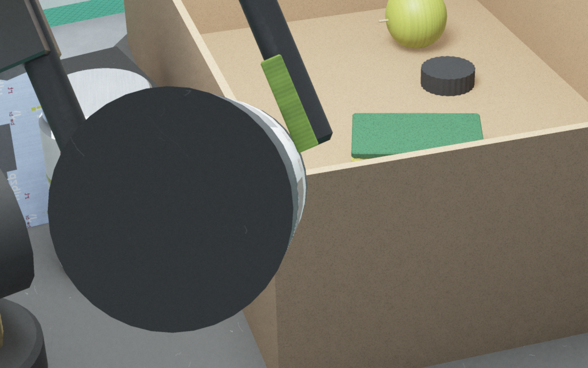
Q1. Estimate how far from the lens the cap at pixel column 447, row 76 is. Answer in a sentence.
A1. In camera coordinates, the cap at pixel column 447, row 76 has a depth of 1.21 metres.

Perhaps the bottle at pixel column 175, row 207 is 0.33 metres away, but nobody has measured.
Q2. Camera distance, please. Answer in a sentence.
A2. The camera sees the bottle at pixel column 175, row 207 at a depth of 0.31 metres.

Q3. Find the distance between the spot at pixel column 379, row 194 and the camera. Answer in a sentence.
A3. Seen from the camera, the spot at pixel column 379, row 194 lies at a depth of 0.79 metres.

